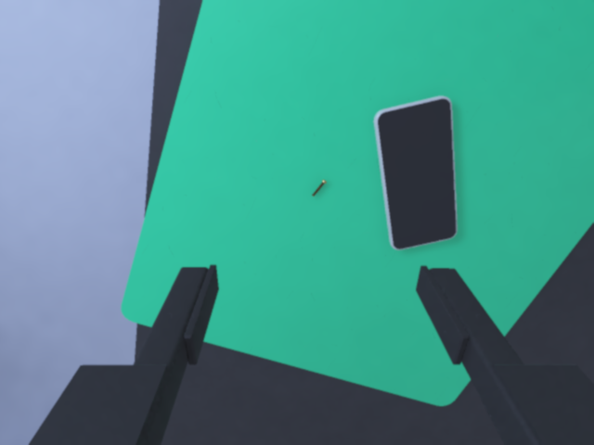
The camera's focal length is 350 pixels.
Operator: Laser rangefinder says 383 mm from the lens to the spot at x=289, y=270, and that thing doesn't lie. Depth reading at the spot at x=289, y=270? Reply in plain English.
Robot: The depth of the spot at x=289, y=270 is 383 mm.
